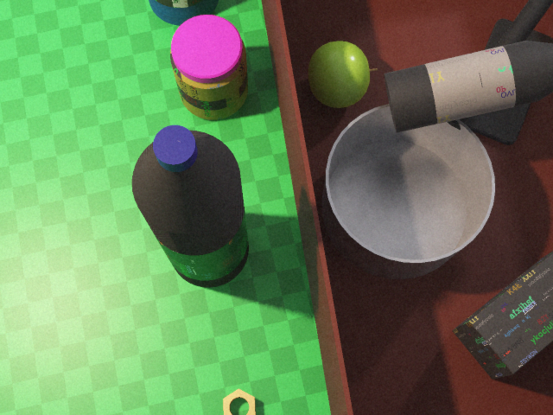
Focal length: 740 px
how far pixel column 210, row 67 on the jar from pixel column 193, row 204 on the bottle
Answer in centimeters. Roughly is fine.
25 cm.
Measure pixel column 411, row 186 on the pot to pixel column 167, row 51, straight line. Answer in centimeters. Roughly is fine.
33 cm.
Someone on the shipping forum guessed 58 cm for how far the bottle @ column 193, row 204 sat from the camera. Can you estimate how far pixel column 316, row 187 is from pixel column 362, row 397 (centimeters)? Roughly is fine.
23 cm.
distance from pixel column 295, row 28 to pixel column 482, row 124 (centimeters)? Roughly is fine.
25 cm.
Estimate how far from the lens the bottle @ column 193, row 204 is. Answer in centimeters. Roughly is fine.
56 cm.
